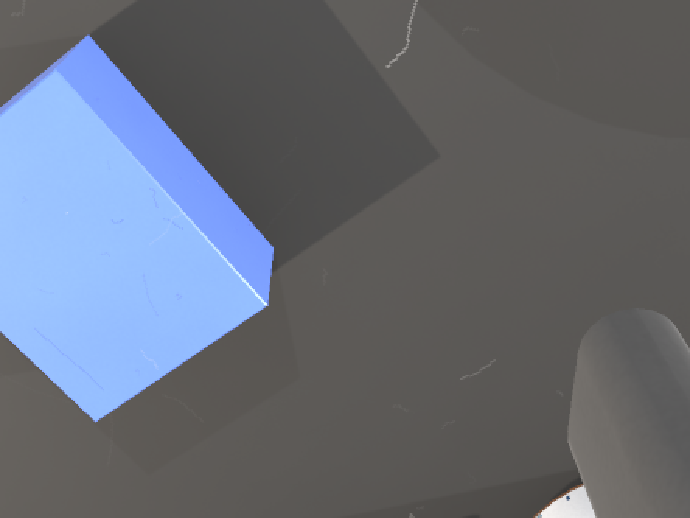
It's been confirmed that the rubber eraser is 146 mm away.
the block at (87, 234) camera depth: 191 mm
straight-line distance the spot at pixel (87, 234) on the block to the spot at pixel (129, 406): 70 mm
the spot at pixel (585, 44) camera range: 205 mm
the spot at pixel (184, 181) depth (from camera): 200 mm
